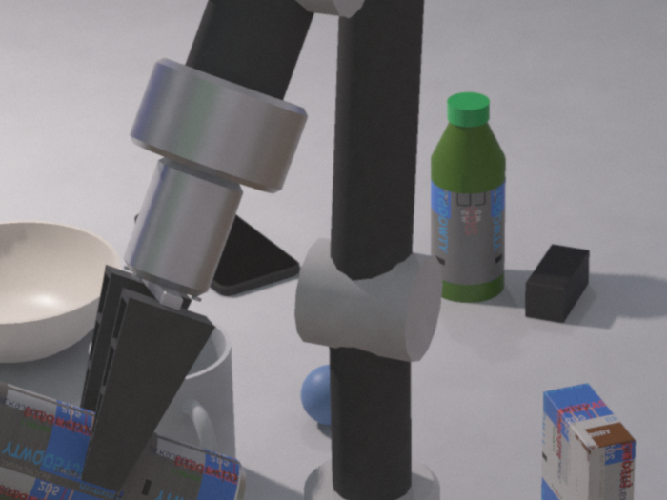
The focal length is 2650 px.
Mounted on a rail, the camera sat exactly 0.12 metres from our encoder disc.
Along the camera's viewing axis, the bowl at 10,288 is 1.899 metres out.
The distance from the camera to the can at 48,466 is 1.203 metres.
